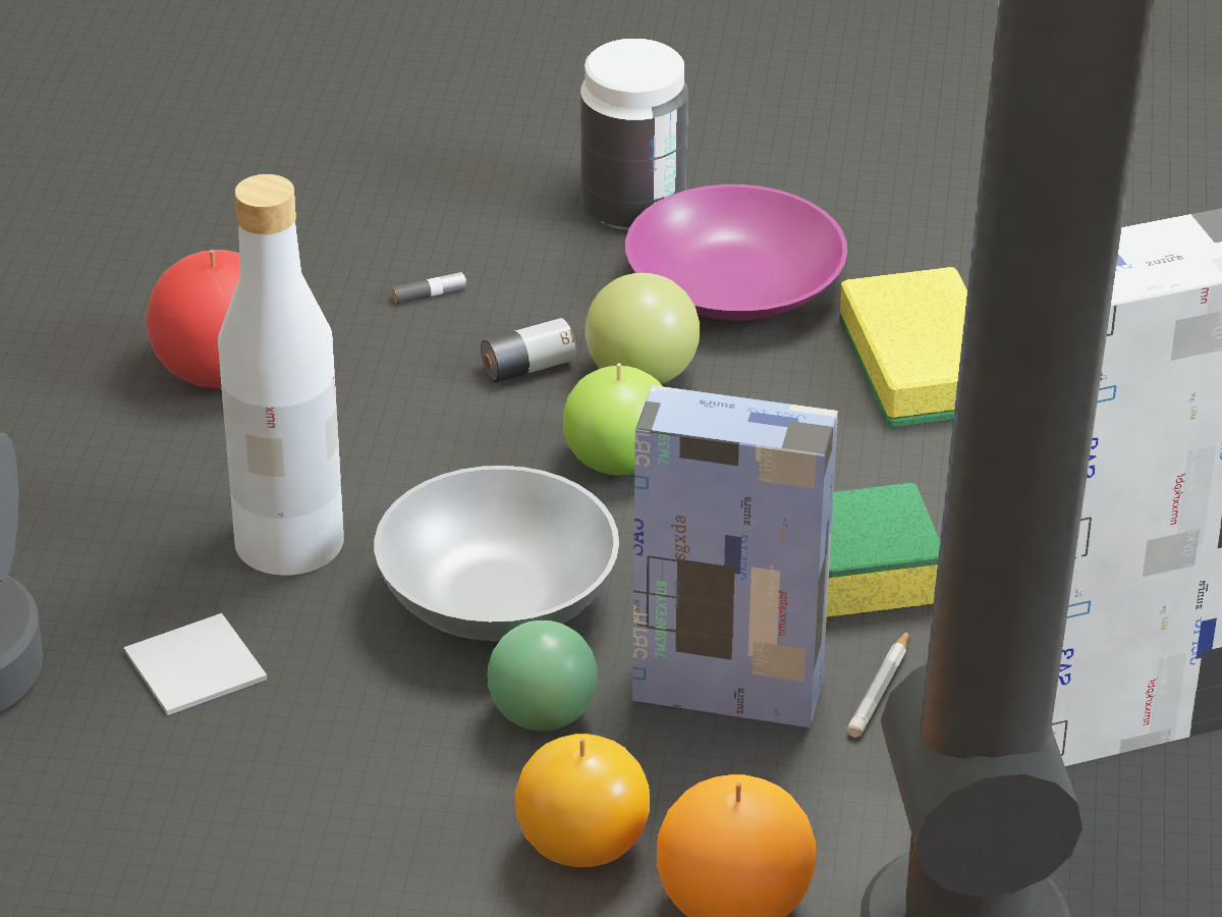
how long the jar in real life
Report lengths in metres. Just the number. 0.1
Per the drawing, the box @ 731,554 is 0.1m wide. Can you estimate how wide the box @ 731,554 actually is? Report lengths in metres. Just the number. 0.1
